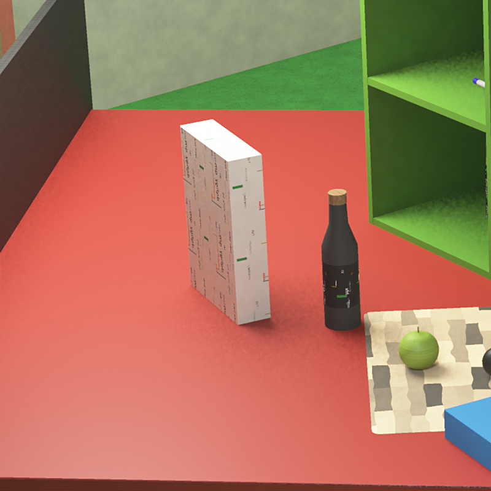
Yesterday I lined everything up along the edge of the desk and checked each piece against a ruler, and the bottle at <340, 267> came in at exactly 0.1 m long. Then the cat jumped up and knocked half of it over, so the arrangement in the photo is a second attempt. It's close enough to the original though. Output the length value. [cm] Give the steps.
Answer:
Physical span ≈ 10.0 cm (from the question)
So the length is 10.0 cm.
